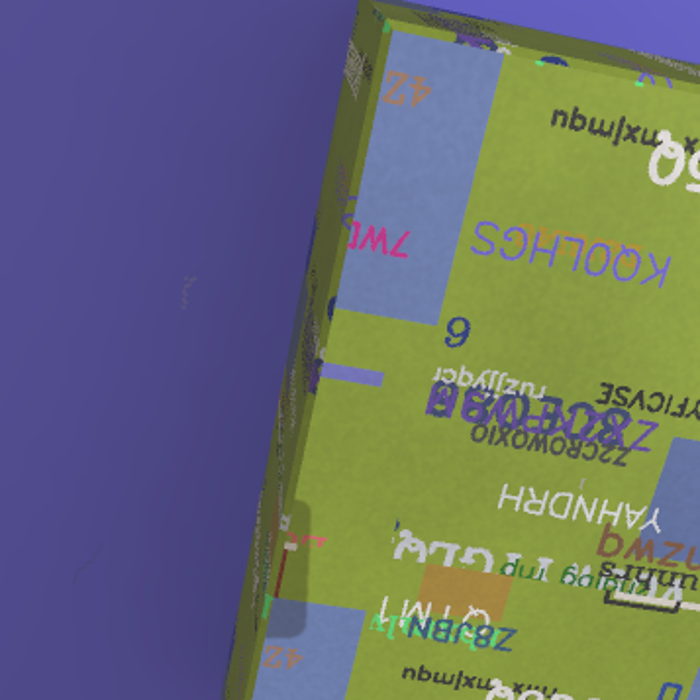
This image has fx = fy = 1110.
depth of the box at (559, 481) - 12 centimeters
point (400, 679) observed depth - 13 centimeters
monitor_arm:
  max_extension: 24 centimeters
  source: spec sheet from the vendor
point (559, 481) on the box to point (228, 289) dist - 5 centimeters
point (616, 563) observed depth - 12 centimeters
